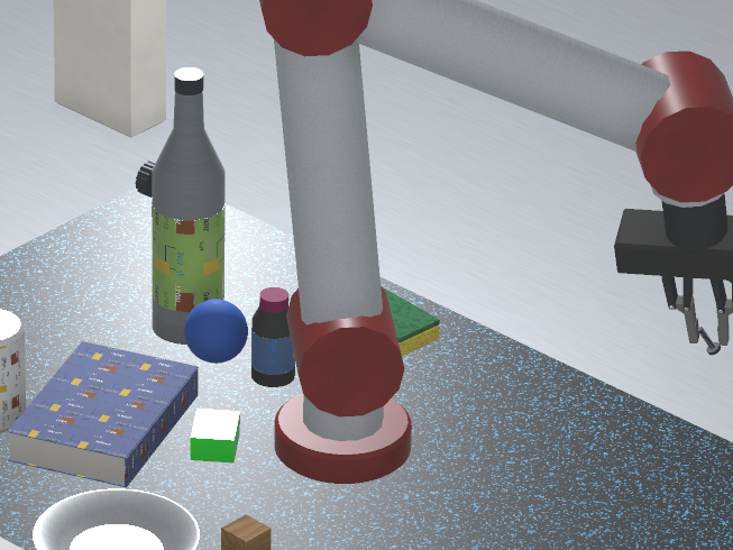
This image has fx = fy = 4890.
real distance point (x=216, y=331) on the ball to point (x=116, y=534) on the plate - 0.3 m
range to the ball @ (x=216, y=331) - 5.1 m
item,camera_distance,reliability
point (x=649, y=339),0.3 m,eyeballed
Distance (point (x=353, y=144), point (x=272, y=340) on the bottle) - 0.4 m
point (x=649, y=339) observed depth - 6.3 m
